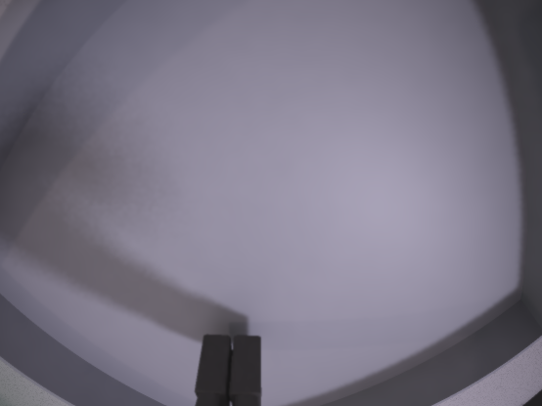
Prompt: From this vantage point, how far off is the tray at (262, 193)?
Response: 7.4 cm

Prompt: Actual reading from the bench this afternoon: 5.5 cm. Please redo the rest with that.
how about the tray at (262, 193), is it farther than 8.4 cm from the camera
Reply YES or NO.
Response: NO

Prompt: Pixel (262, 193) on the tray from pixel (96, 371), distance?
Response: 10.1 cm

